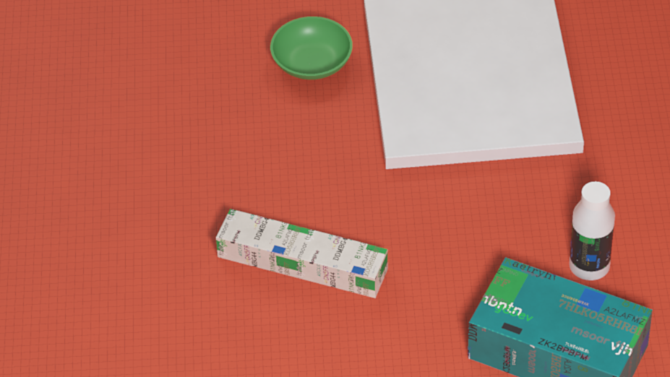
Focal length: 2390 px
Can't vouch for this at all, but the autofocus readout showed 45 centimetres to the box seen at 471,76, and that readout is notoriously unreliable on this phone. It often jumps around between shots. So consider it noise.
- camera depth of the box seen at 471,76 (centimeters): 281
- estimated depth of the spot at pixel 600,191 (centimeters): 255
